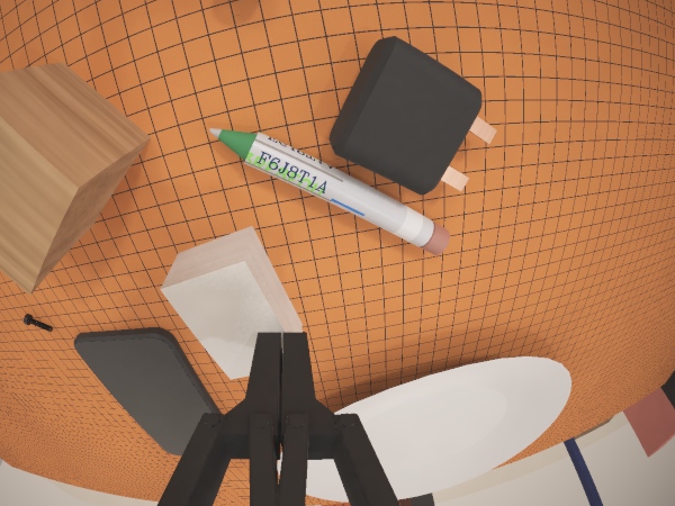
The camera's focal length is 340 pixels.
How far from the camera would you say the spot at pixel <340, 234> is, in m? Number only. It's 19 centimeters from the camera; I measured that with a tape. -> 0.19
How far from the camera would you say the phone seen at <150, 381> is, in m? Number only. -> 0.231
